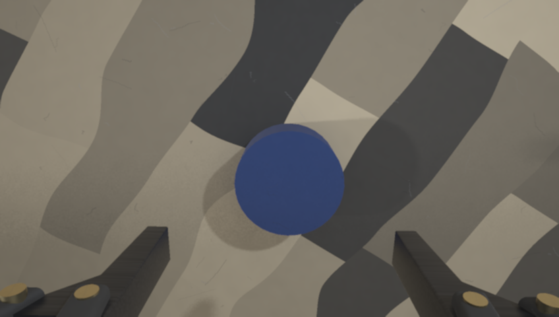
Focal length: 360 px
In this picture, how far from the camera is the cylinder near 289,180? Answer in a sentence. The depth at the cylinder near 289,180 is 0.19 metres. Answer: The distance between the lens and the cylinder near 289,180 is 0.19 metres.
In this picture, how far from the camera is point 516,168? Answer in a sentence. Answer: Measured from the camera, point 516,168 is 0.214 metres away.
